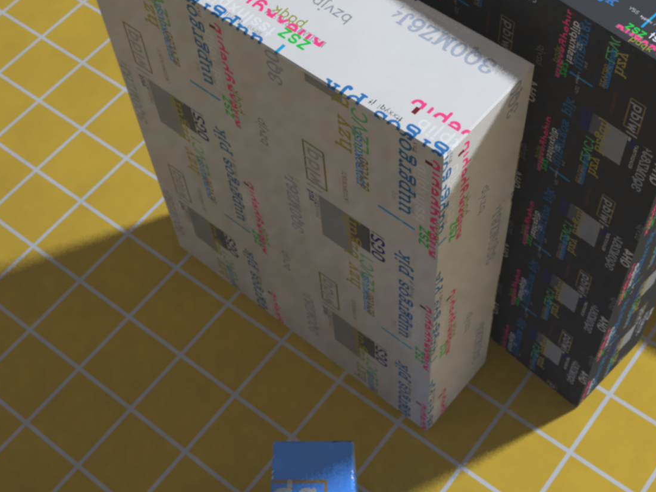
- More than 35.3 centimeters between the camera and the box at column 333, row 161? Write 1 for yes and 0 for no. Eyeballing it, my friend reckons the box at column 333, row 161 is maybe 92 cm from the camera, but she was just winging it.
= 1
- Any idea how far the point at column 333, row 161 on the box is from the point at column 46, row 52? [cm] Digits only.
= 39.9
